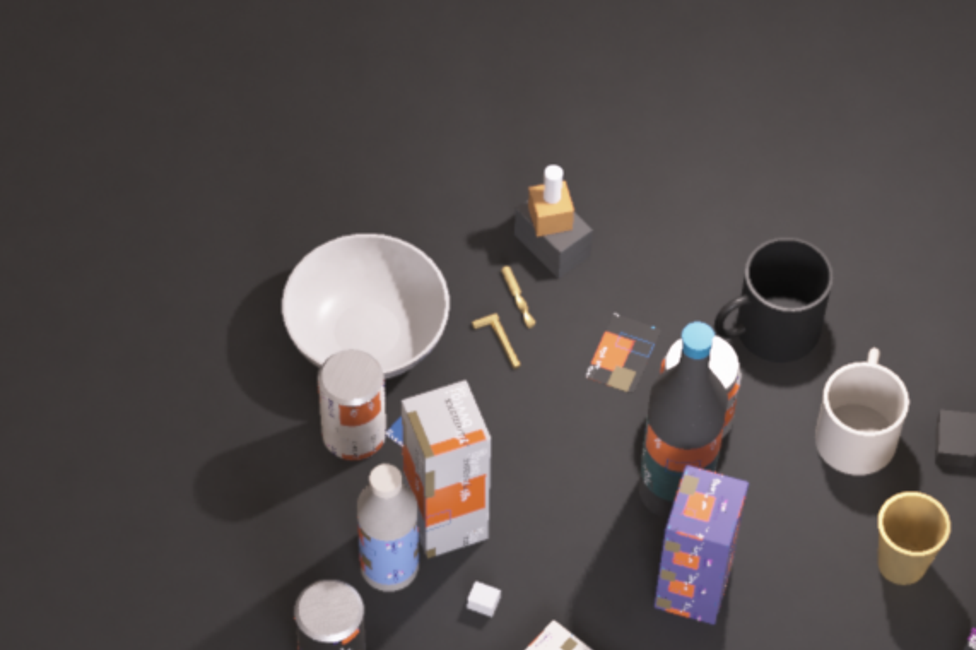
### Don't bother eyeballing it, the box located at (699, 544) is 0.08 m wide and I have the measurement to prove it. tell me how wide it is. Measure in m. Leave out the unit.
0.08

